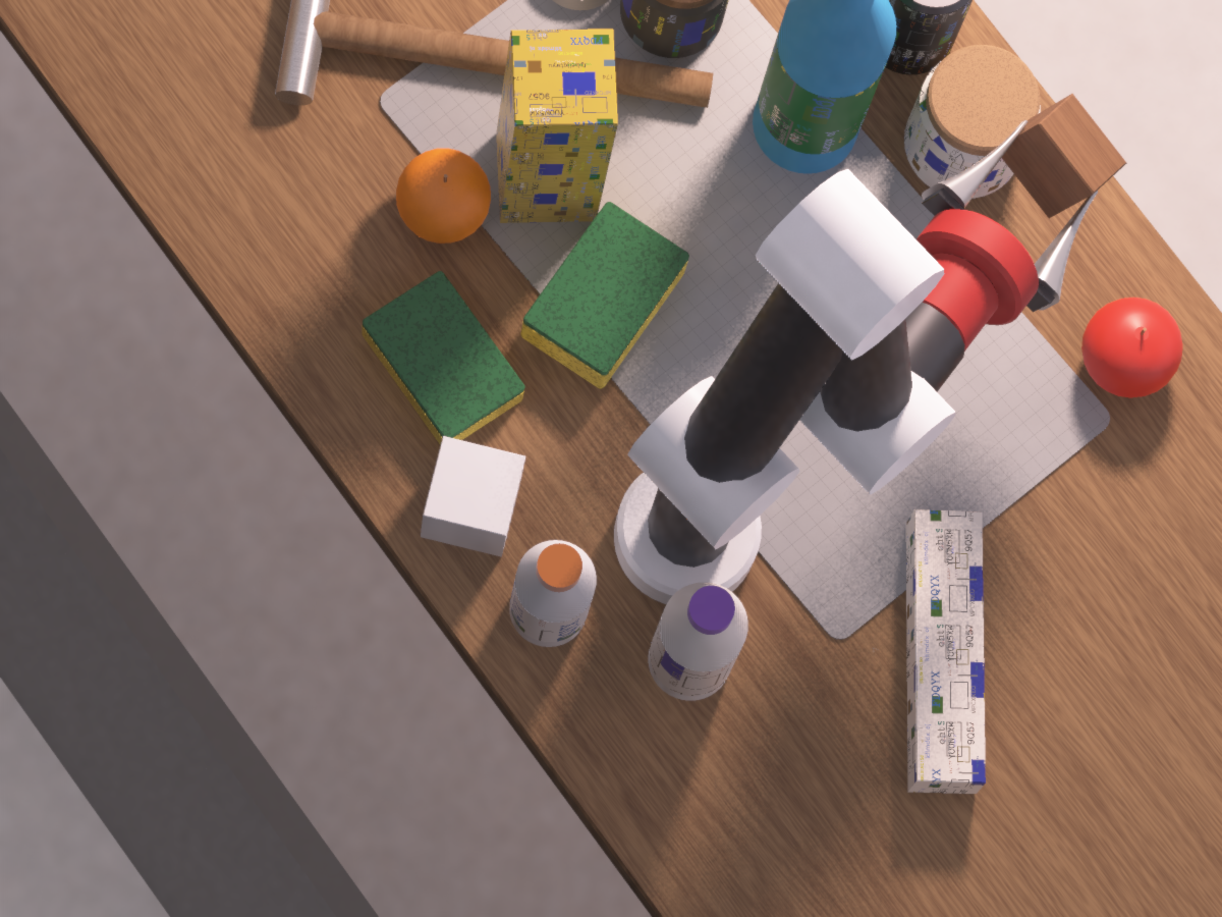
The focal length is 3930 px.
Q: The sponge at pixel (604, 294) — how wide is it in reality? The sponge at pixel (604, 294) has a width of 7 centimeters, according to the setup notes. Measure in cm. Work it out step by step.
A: Actual size = 7.0 cm (your figure)
No estimate is needed, so the answer is 7.0 cm.
